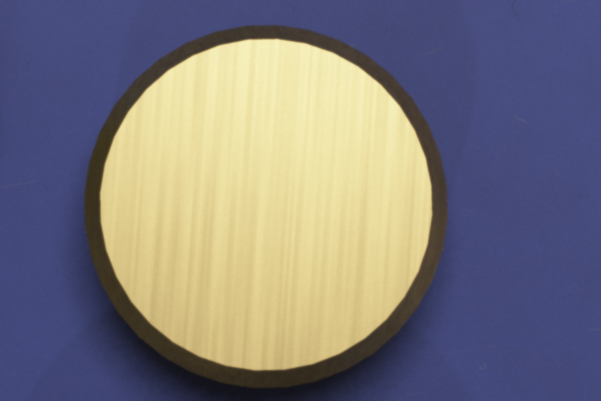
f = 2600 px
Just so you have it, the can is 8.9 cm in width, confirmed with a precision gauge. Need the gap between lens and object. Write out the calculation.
True span: about 8.9 cm (your figure)
Endpoints: (110, 300), (421, 113)
Span in pixels = sqrt((421 - 110)^2 + (300 - 113)^2) = 363 px
Depth = focal length * true span / span in pixels = 2600 * 8.9 / 363 = 63.7 cm
